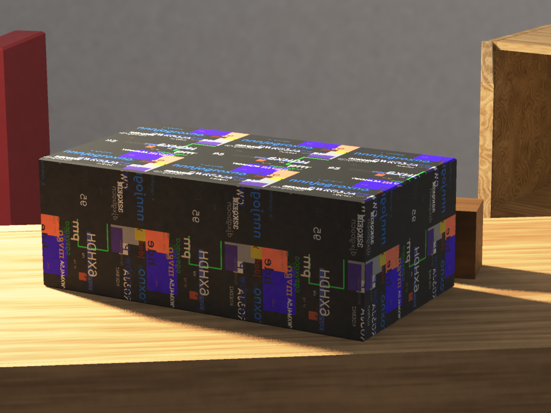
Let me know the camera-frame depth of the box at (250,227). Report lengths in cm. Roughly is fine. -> 76 centimeters.
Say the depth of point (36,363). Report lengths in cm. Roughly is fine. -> 72 centimeters.
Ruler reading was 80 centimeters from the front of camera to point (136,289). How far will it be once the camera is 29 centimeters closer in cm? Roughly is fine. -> 51 centimeters.
